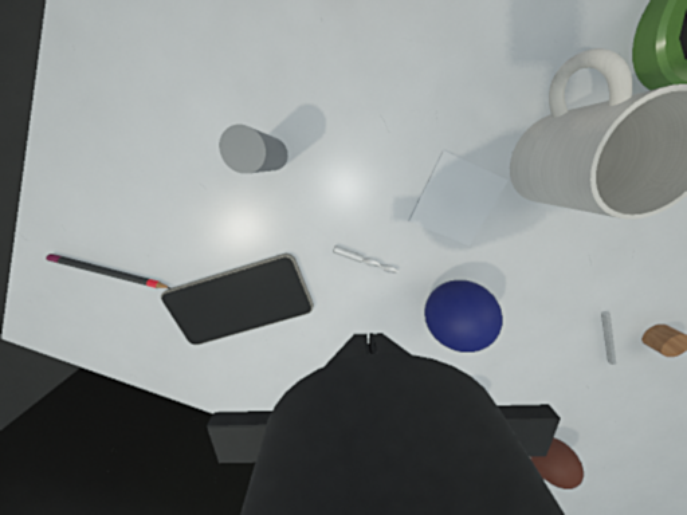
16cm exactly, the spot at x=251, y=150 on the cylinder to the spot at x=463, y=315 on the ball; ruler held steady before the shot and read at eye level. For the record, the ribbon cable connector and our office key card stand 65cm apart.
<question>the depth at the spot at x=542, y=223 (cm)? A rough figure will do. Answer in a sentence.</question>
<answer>Seen from the camera, the spot at x=542, y=223 lies at a depth of 20cm.</answer>
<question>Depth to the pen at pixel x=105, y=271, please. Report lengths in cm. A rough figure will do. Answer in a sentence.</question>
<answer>The pen at pixel x=105, y=271 is at a depth of 20cm.</answer>
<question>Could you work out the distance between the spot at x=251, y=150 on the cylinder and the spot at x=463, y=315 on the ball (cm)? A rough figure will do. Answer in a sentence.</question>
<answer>Going straight from the spot at x=251, y=150 on the cylinder to the spot at x=463, y=315 on the ball covers 16cm.</answer>
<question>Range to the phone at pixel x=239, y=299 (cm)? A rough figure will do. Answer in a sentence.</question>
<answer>The distance between the lens and the phone at pixel x=239, y=299 is 21cm.</answer>
